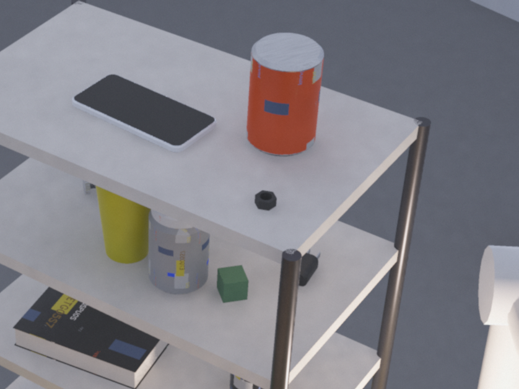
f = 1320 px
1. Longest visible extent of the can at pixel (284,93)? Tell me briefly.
13 centimeters.
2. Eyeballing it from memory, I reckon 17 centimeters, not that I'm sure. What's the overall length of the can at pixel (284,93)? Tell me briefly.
About 13 centimeters, I think.
